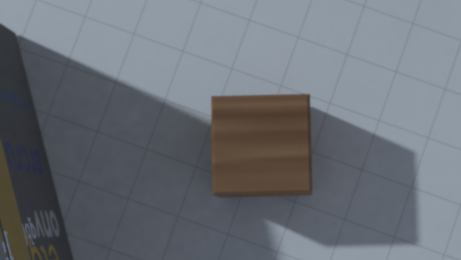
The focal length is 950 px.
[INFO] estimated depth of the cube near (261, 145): 27.2 centimetres
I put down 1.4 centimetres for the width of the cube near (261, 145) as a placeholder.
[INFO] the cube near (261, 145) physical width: 2.8 centimetres
